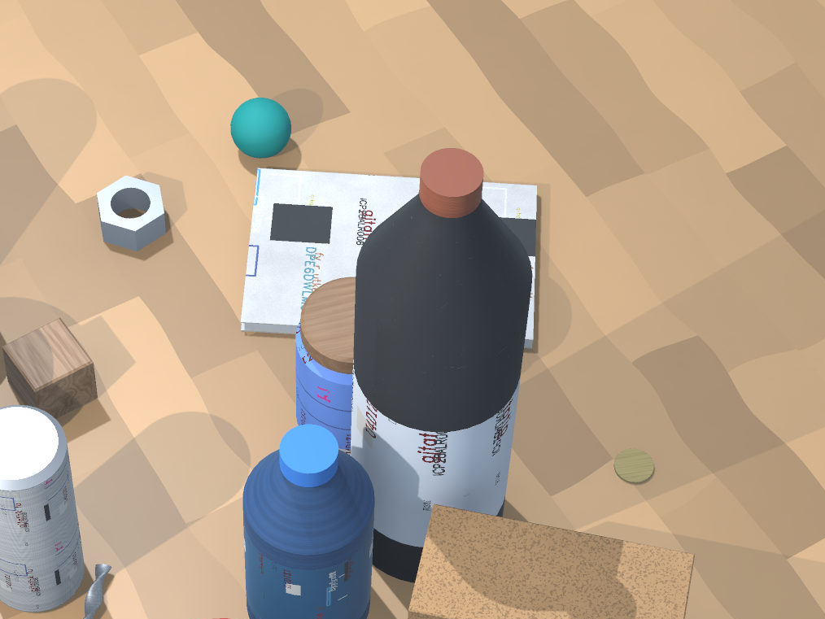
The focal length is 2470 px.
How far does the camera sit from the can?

1.28 meters from the camera.

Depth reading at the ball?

Roughly 1.54 meters.

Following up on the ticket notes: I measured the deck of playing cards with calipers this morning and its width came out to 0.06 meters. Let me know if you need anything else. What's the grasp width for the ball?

It's about 0.04 meters across.

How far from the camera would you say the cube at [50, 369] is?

It's roughly 1.42 meters from the lens.

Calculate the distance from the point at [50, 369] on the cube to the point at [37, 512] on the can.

Close to 0.15 meters.

